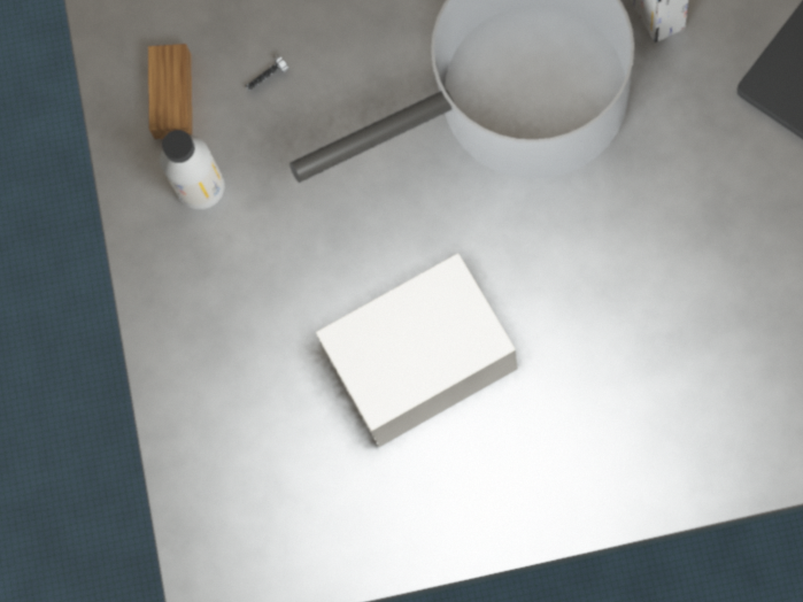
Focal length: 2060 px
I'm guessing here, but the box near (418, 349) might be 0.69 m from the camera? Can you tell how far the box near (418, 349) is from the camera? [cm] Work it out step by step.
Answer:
True size ≈ 15.9 cm
Edges: (347, 390), (491, 309)
Size in pixels = √((491 - 347)² + (390 - 309)²) = 165 px
Depth = focal length × true size / size in pixels = 2060 × 15.9 / 165 = 198.5 cm
